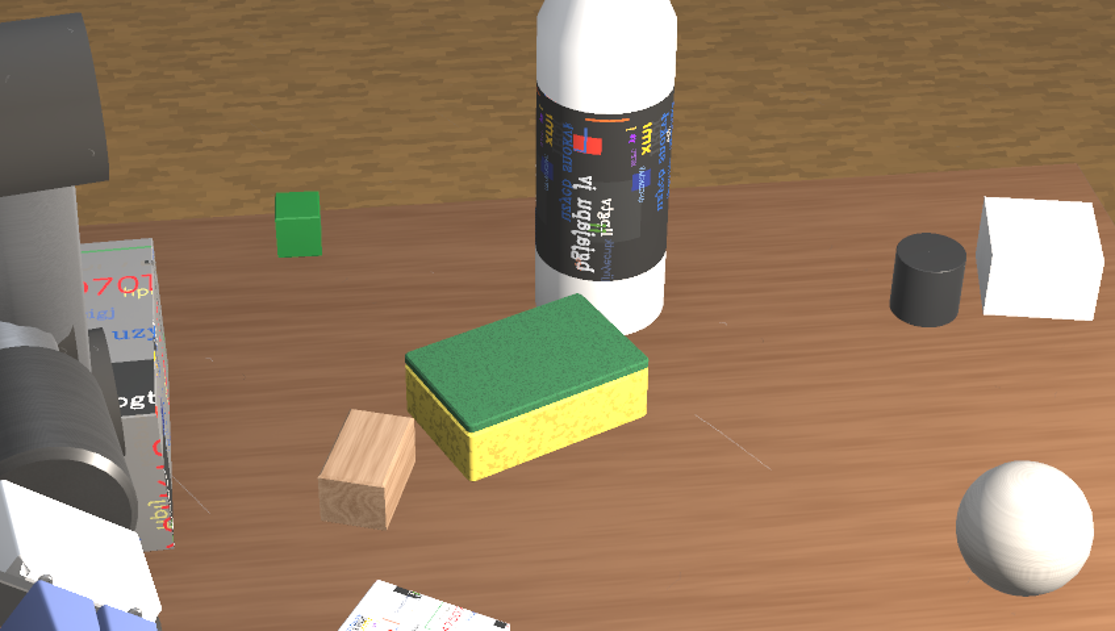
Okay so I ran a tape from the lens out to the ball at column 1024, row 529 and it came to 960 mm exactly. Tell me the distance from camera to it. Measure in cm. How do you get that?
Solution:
Depth = 96.0 cm (your figure)
So the depth is 96.0 cm.
